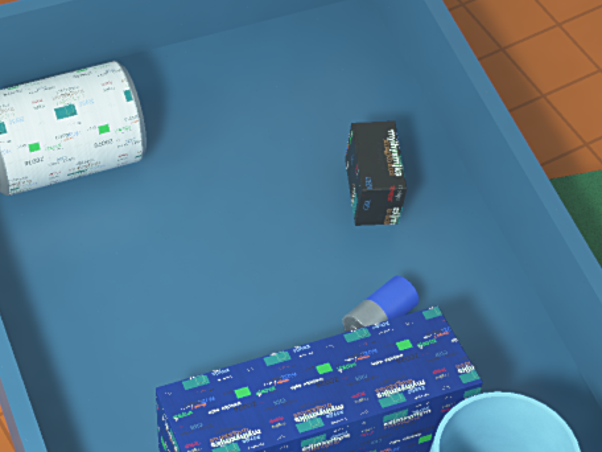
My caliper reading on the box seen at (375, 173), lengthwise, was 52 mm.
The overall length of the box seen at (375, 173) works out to 52 mm.
